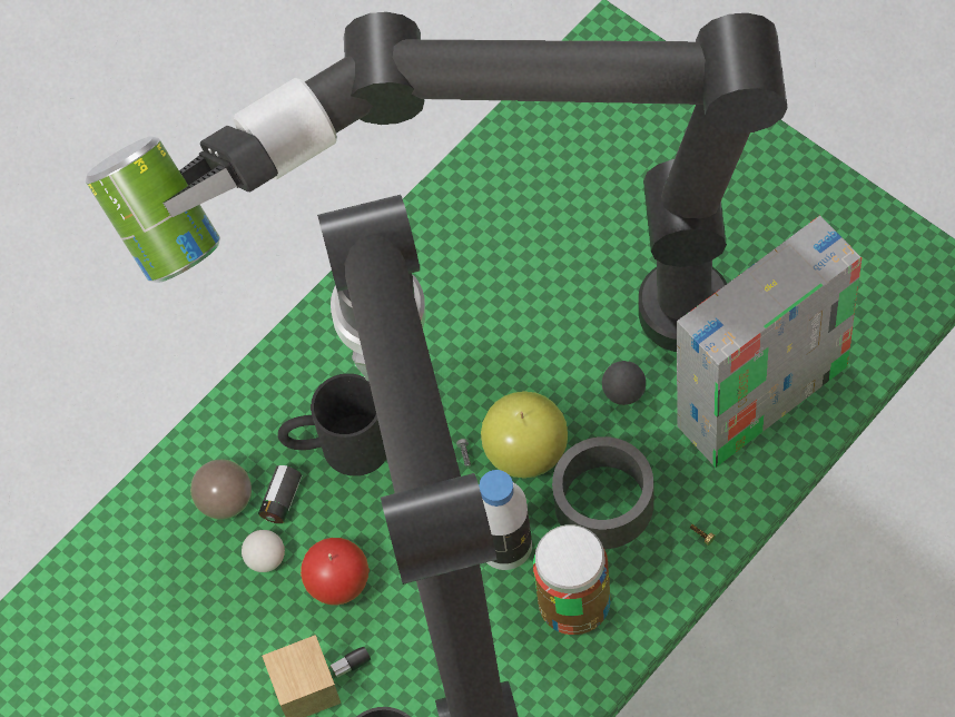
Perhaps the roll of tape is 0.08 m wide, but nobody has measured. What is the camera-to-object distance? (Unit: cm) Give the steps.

Real span ≈ 9.2 cm
Endpoints: (554, 495), (653, 489)
Apparent span = √((653 - 554)² + (495 - 489)²) = 99 px
Focal length ≈ 2510 px
Distance from the camera = focal length · real span / apparent span = 2510 · 9.2 / 99 = 233.3 cm
